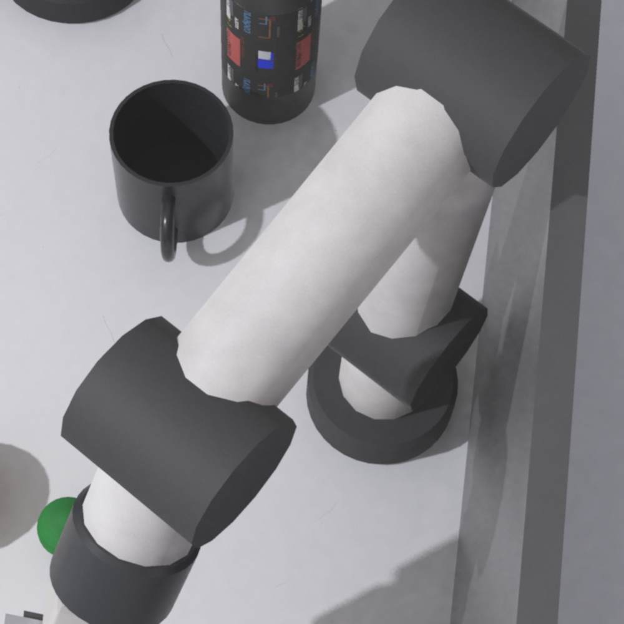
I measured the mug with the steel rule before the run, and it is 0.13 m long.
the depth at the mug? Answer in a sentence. It's 1.32 m away.
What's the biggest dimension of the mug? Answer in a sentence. It's 0.13 m long.
